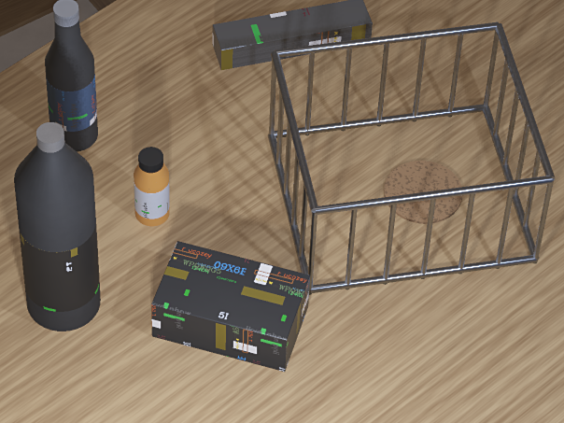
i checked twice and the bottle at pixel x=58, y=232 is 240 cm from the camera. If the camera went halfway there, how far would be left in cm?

120 cm.

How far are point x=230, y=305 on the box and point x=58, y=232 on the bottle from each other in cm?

22 cm.

